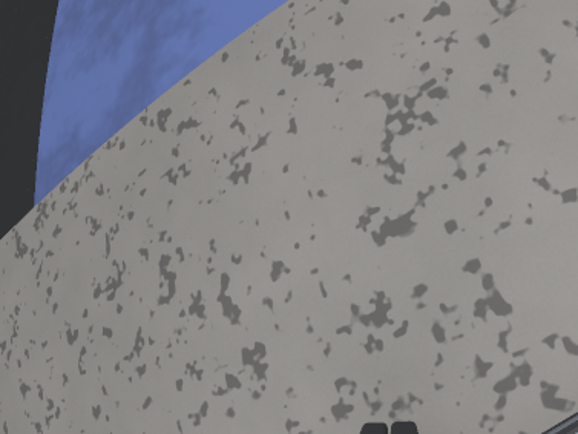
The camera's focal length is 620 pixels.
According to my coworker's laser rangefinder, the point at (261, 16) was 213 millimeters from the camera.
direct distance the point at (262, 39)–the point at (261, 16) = 13 millimeters
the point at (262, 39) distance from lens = 206 millimeters
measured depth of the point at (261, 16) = 213 millimeters
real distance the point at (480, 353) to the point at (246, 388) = 72 millimeters
